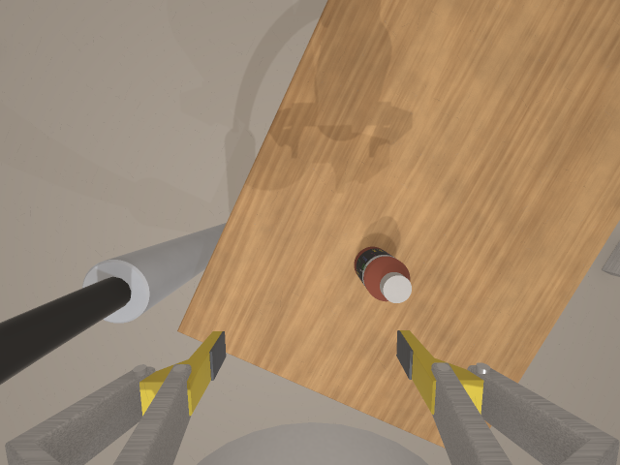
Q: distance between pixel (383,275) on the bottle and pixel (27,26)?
Roughly 1541 mm in a straight line.
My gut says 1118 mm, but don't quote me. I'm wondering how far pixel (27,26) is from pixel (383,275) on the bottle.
They're about 1541 mm apart.
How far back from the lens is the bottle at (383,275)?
That's 295 mm.
